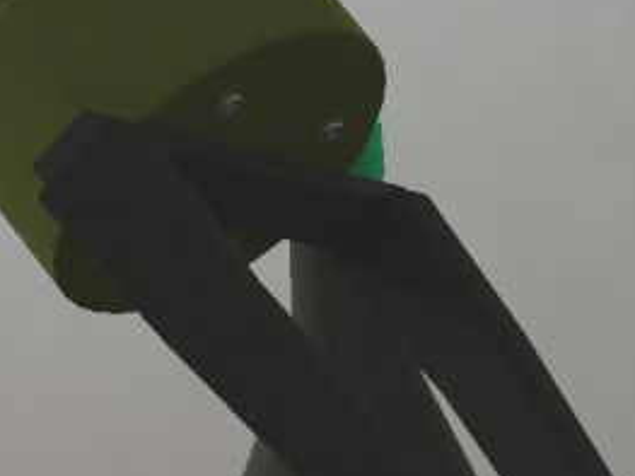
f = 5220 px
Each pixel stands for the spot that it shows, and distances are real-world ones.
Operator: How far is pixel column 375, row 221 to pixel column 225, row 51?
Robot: It comes to 0.07 m.
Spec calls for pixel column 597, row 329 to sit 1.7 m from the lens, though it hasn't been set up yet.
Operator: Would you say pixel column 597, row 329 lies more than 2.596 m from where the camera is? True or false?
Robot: False
